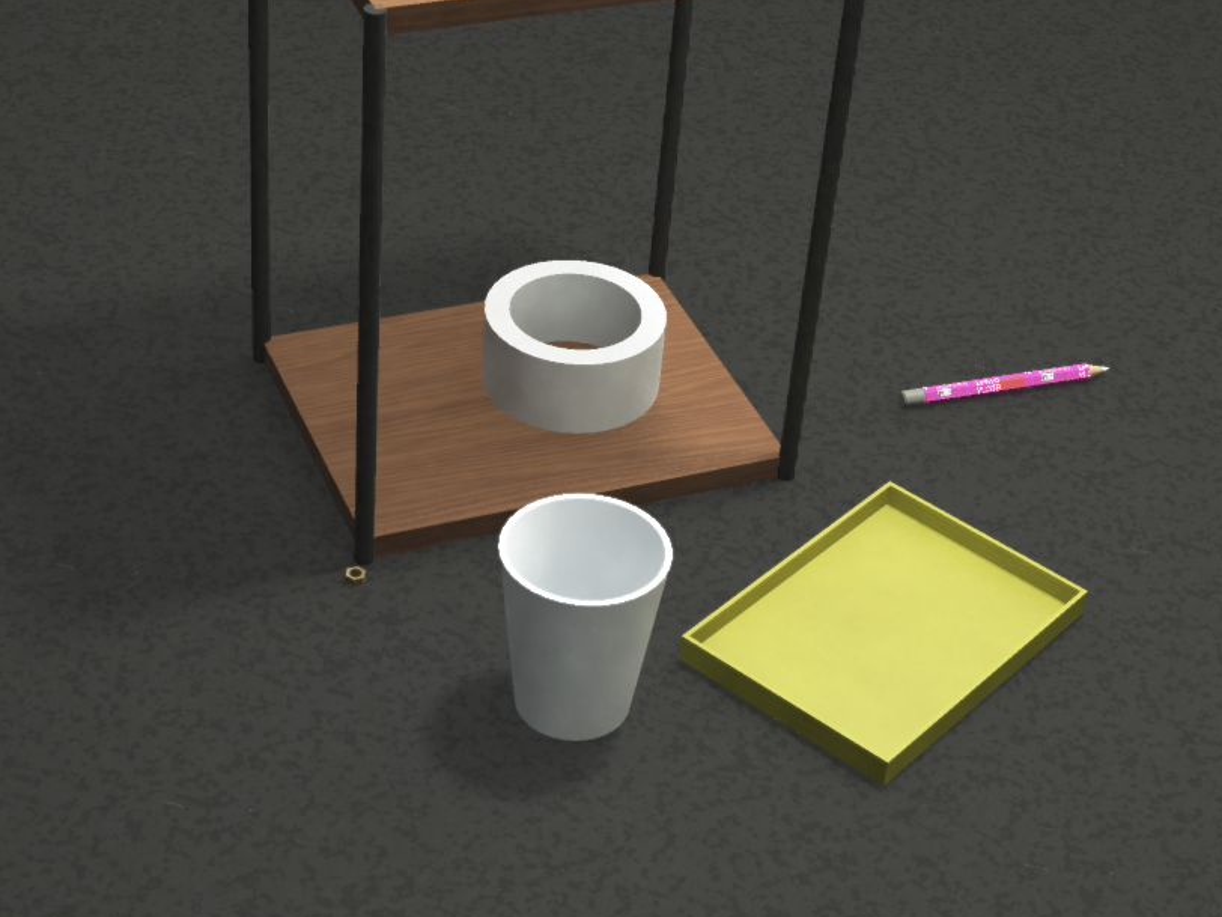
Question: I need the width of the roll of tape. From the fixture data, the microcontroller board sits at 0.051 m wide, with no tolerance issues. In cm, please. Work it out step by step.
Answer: Distance from the camera ~ 150.0 cm
Edges: (484, 341), (661, 352)
Size in the image = sqrt((661 - 484)**2 + (352 - 341)**2) = 177 px
Focal length ~ 2660 px
Physical size = distance from the camera * size in the image / focal length = 150.0 * 177 / 2660 = 10.0 cm
